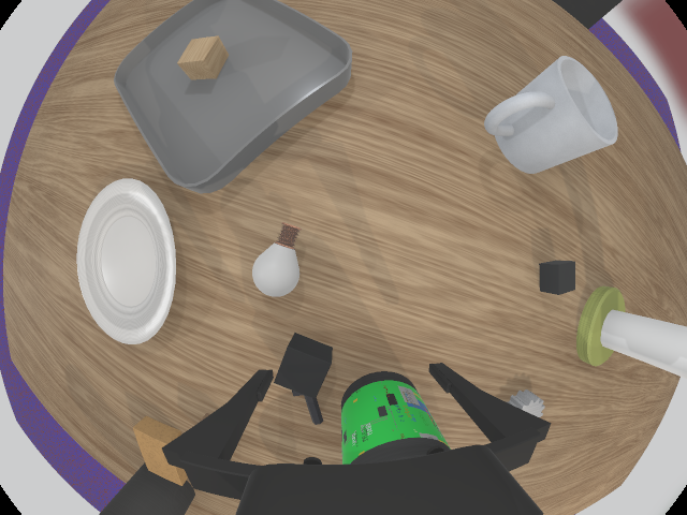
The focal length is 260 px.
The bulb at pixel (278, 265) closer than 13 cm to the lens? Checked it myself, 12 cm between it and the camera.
Yes
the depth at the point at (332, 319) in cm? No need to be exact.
Depth: 14 cm.
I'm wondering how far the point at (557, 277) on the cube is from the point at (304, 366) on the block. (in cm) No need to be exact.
It comes to 17 cm.
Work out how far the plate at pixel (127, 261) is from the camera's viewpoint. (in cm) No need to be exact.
14 cm from the camera.
